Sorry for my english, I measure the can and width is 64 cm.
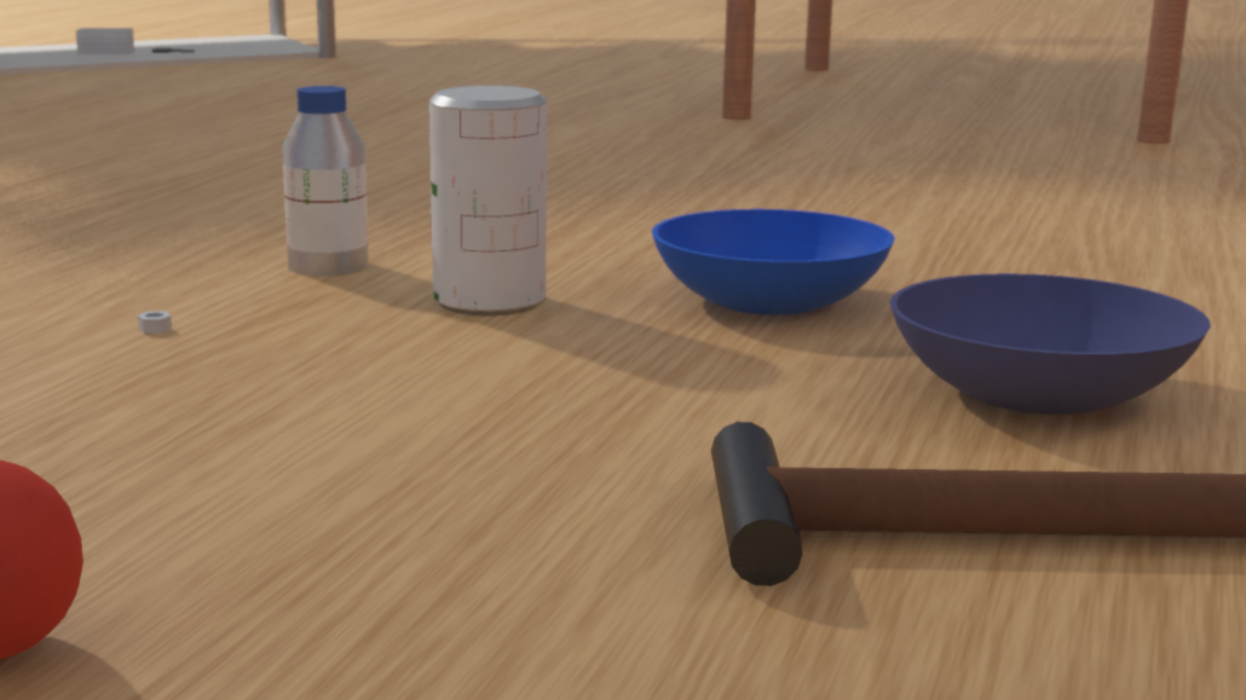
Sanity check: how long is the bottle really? 115 mm.
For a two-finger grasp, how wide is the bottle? 49 mm.
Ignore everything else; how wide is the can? I think there's been a mix-up: it looks like 64 mm, not 64 cm.
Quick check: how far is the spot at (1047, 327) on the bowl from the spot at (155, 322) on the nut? 477 mm.
